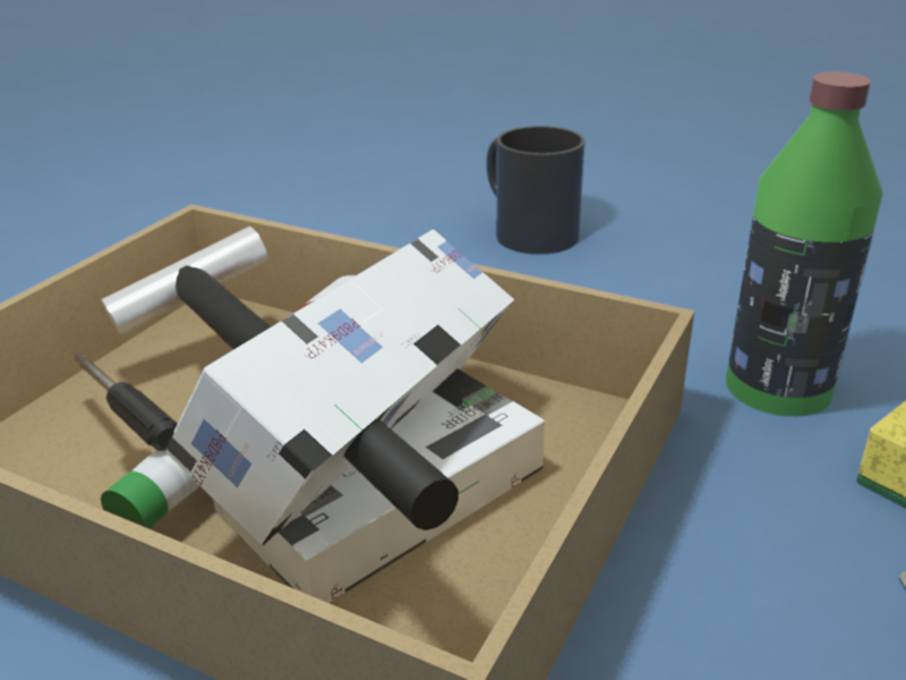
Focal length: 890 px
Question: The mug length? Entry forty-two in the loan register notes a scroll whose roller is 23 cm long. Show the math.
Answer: Depth ≈ 79.1 cm
Endpoints: (529, 253), (537, 126)
Size in the image = sqrt((537 - 529)^2 + (253 - 126)^2) = 127 px
Actual size = depth * size in the image / focal length = 79.1 * 127 / 890 = 11.3 cm
